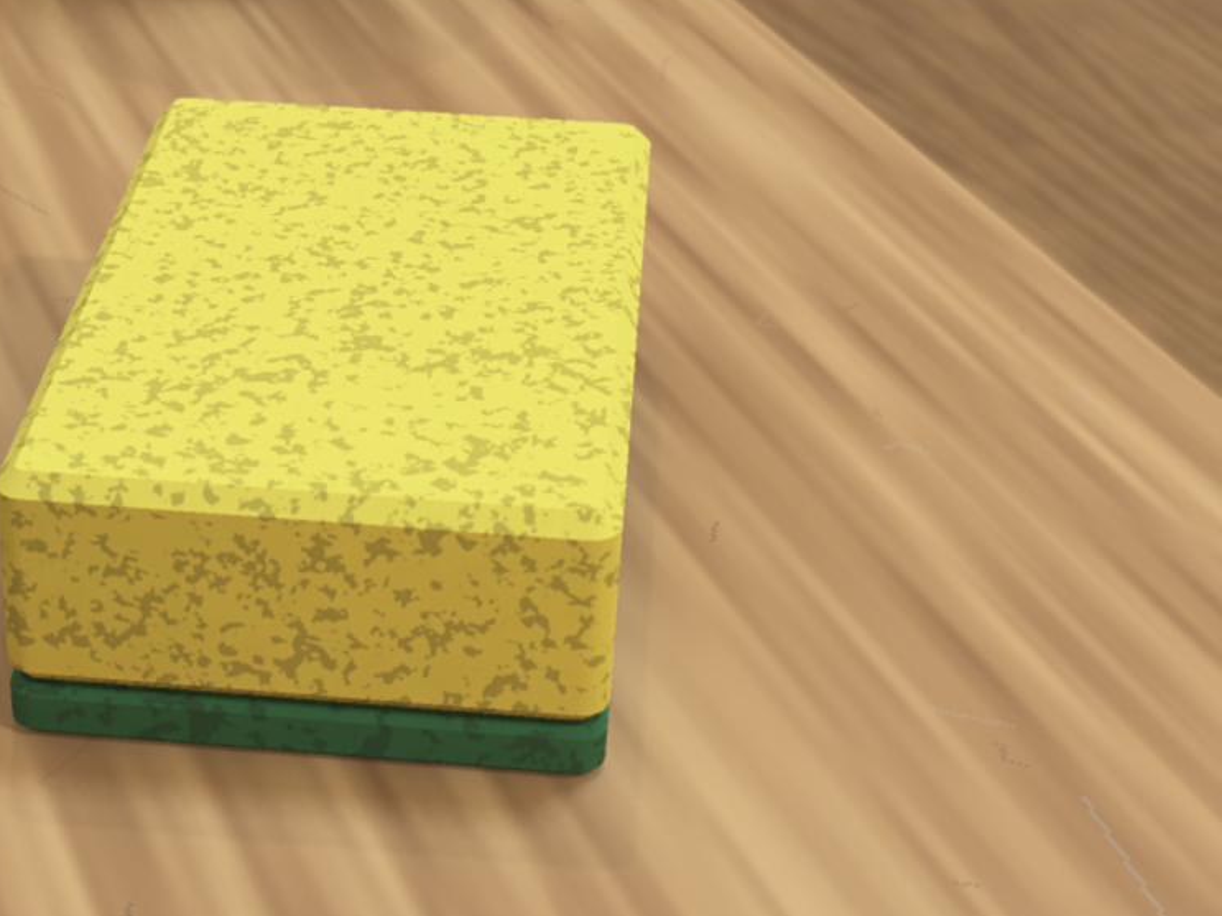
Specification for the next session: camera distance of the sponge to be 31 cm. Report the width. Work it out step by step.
Distance from the camera ≈ 26.5 cm
Endpoints: (29, 407), (628, 451)
Size in pixels = sqrt((628 - 29)^2 + (451 - 407)^2) = 601 px
Focal length ≈ 2690 px
True size = distance from the camera * size in pixels / focal length = 26.5 * 601 / 2690 = 5.9 cm
